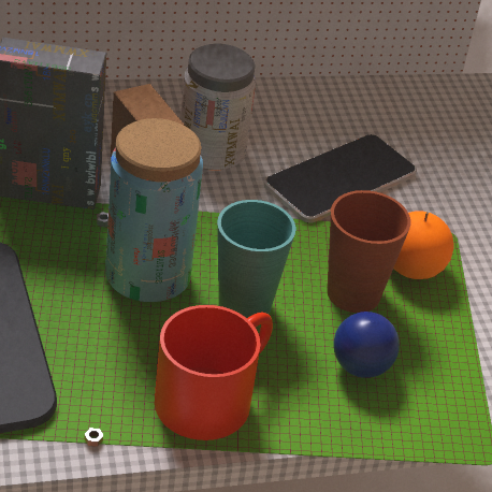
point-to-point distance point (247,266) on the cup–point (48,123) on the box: 9.3 in
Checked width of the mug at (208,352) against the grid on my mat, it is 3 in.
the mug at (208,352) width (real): 3 in
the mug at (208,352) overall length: 4.3 in
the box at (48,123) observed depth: 46.9 in
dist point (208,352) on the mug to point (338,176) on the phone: 11.7 in
